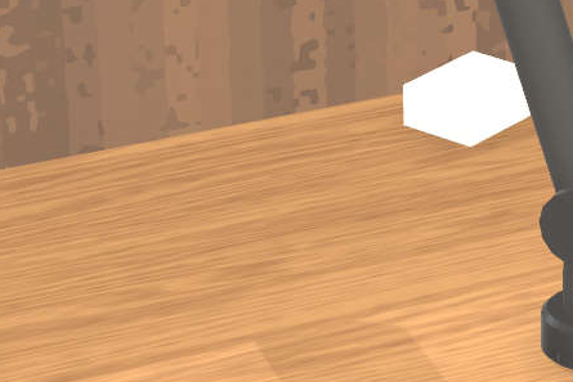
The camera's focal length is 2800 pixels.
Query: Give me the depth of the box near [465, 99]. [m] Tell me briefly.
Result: Roughly 2.3m from the viewpoint.
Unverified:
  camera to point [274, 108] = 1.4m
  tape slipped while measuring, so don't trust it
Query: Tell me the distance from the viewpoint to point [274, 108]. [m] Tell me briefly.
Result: Estimated at 2.5m.
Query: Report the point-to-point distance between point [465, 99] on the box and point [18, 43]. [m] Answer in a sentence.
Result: That's roughly 0.4m.
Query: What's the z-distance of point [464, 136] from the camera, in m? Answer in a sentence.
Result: It's roughly 2.3m from the lens.
